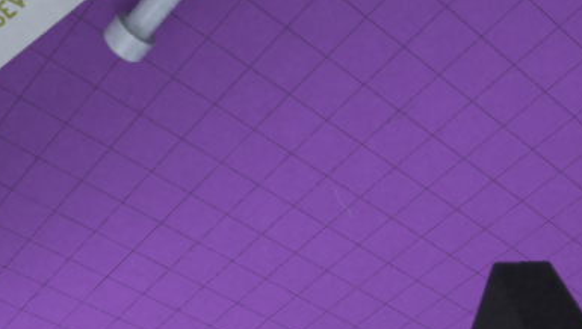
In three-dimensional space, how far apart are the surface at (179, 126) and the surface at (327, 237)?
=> 7 cm.
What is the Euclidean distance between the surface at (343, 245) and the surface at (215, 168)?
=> 5.8 cm.
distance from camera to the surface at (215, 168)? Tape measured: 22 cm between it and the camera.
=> 22 cm.
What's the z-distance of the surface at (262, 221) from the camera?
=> 23.7 cm.
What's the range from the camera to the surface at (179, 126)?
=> 20.8 cm.
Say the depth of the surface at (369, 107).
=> 21.6 cm.
